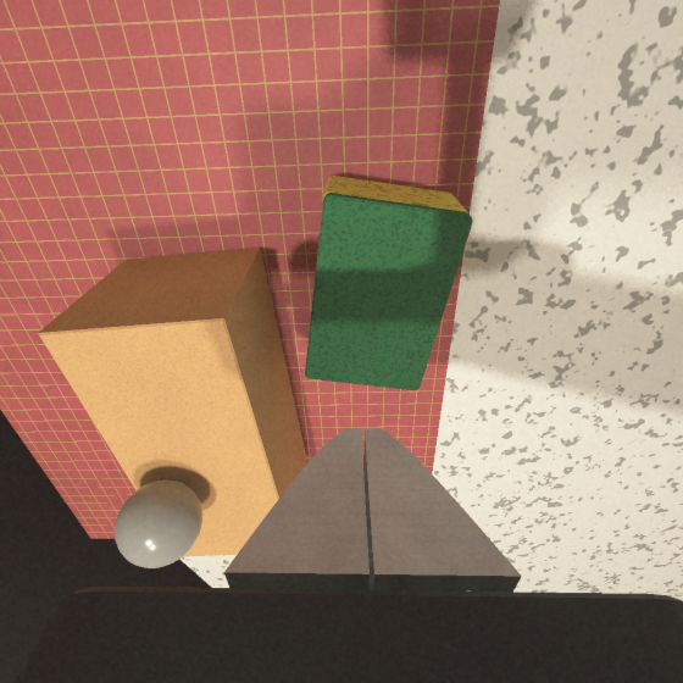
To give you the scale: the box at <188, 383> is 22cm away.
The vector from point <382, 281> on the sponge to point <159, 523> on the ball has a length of 19cm.
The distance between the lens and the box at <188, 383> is 22cm.
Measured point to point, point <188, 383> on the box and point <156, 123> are 16cm apart.
